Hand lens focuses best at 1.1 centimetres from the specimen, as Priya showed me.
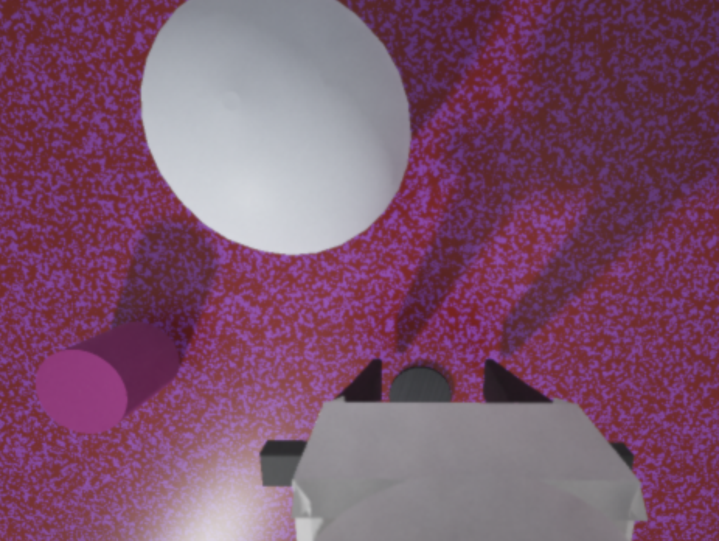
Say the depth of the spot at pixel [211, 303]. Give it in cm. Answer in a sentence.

The distance between the lens and the spot at pixel [211, 303] is 15.6 centimetres.

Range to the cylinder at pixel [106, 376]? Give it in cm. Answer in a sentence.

The distance between the lens and the cylinder at pixel [106, 376] is 13.5 centimetres.

